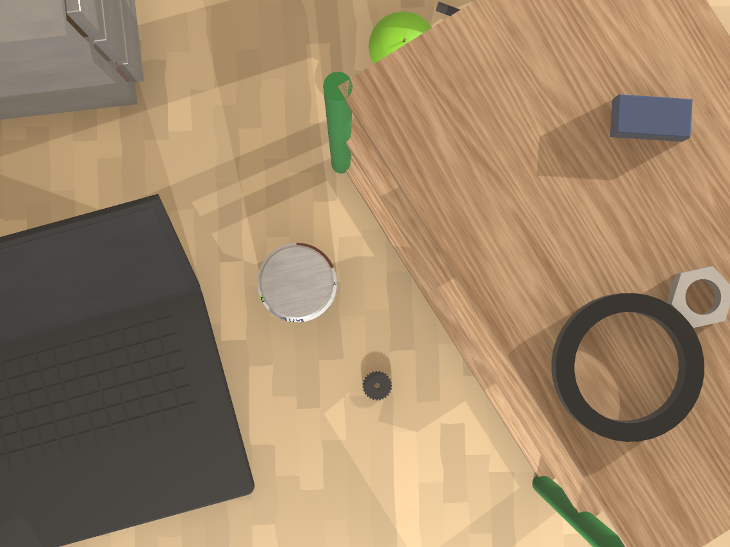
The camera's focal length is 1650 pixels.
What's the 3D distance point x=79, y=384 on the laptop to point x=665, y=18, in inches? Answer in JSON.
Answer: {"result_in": 33}
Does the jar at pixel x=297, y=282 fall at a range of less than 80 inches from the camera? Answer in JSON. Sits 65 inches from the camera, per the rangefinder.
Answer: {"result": true}
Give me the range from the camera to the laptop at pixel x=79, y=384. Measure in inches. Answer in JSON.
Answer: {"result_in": 70}
